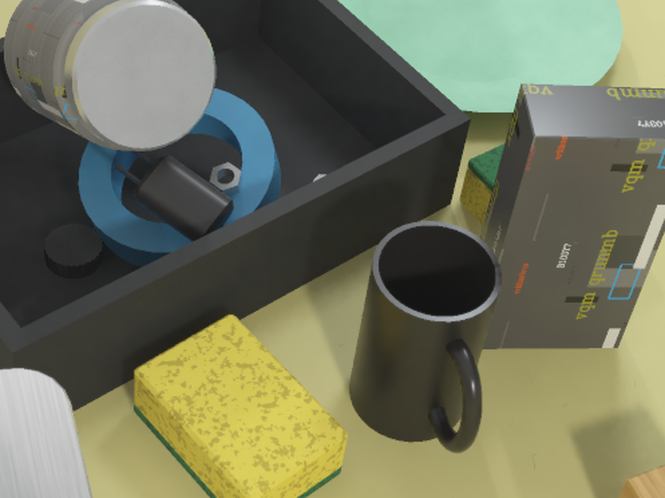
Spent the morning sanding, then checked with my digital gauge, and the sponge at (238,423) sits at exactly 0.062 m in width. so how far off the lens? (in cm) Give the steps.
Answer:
Actual size = 6.2 cm (from the question)
Edge pixels: (184, 468), (291, 373)
Size in the image = √((291 - 184)² + (468 - 373)²) = 143 px
Focal length ≈ 1420 px
Depth = focal length × actual size / size in the image = 1420 × 6.2 / 143 = 61.6 cm
